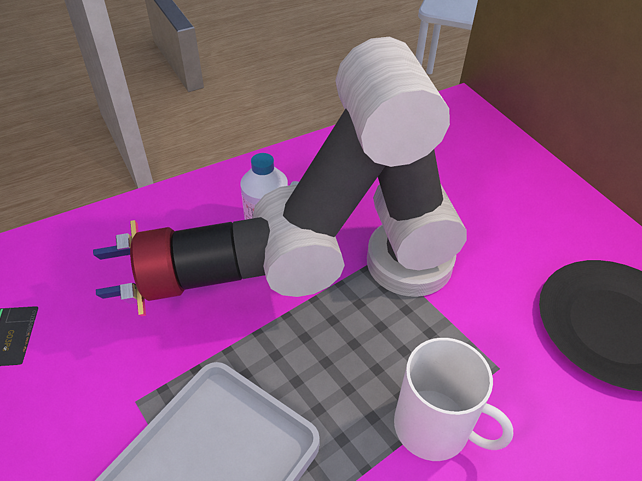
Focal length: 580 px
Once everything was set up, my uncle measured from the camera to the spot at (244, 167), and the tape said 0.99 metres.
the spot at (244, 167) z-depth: 0.99 metres
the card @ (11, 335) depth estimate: 0.76 metres
